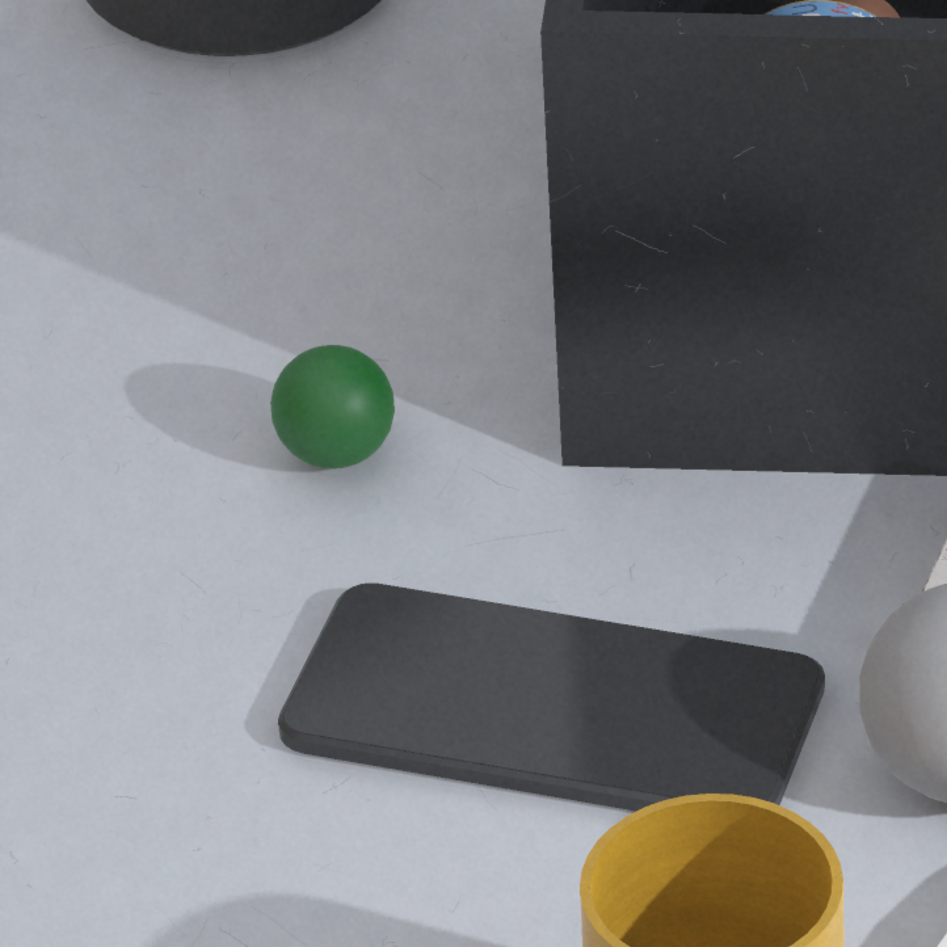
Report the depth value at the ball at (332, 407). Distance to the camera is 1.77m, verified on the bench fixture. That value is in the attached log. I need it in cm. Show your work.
Depth = 177.0 cm (your figure)
There's nothing to calculate: the depth is 177.0 cm.
